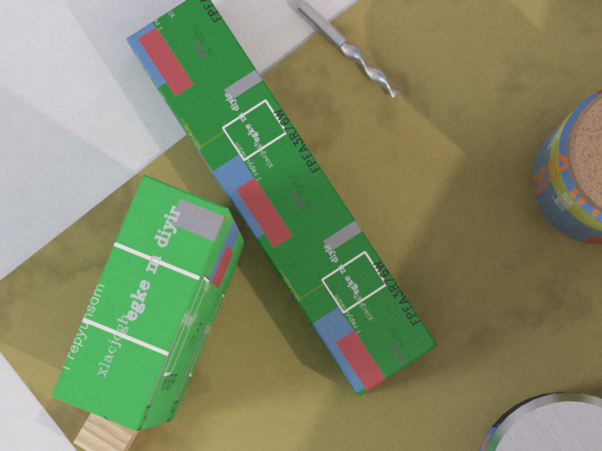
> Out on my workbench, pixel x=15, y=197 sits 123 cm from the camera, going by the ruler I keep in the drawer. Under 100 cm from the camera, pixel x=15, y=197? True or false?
false
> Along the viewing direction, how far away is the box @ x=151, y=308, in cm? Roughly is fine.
The box @ x=151, y=308 is at a depth of 96 cm.
